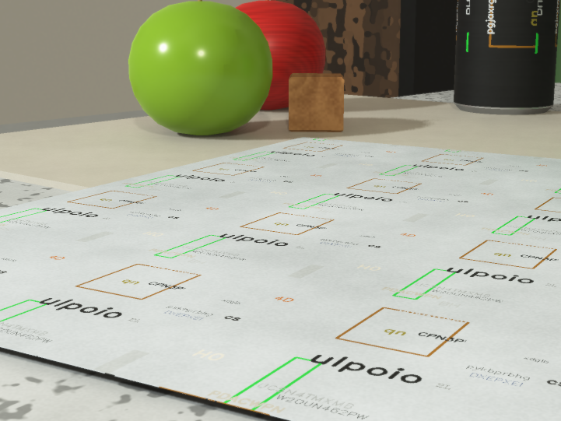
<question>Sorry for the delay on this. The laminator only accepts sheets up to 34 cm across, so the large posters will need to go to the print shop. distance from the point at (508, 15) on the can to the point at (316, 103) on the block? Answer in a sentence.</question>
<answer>From the point at (508, 15) on the can to the point at (316, 103) on the block it is 15.4 cm.</answer>
